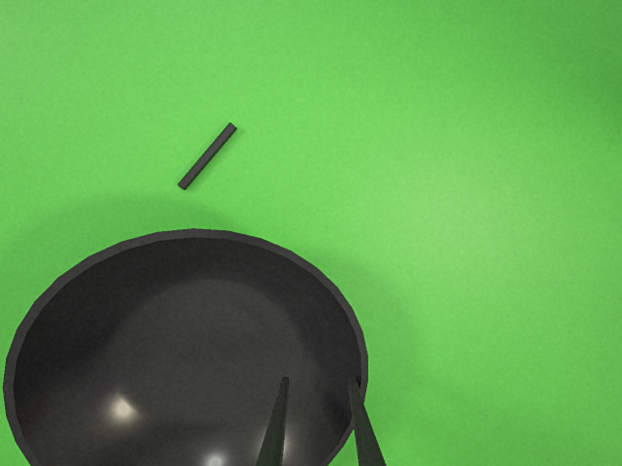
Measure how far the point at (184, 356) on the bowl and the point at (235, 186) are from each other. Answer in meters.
0.08 metres
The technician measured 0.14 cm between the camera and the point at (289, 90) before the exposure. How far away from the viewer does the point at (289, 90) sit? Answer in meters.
Roughly 0.136 metres. The 0.14 cm figure must have the wrong number or unit.
